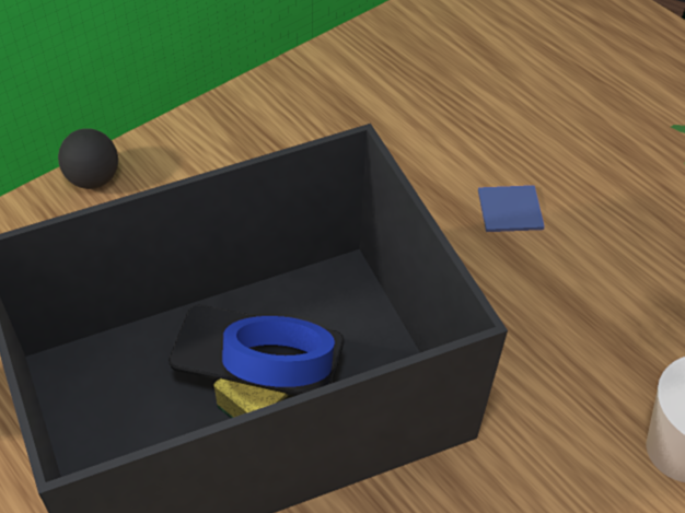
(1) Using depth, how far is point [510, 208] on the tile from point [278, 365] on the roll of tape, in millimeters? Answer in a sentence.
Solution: The Euclidean distance from point [510, 208] on the tile to point [278, 365] on the roll of tape measures 393 mm.
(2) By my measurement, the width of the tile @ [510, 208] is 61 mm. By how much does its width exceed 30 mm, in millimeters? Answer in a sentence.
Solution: Going by the figure you gave, it's 31 mm.
